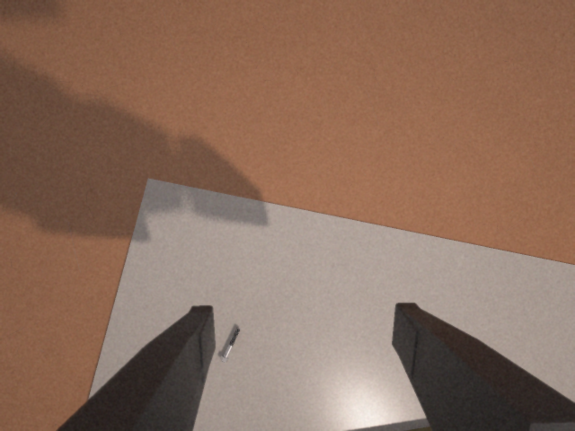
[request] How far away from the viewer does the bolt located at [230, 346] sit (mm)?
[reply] approx. 181 millimetres
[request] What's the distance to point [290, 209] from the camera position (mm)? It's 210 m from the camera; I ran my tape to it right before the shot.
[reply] I think there's been a mix-up: it looks like 208 millimetres, not 210 m.
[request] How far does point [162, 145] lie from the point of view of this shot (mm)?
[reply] approx. 198 millimetres
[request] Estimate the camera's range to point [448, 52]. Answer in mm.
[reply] approx. 267 millimetres
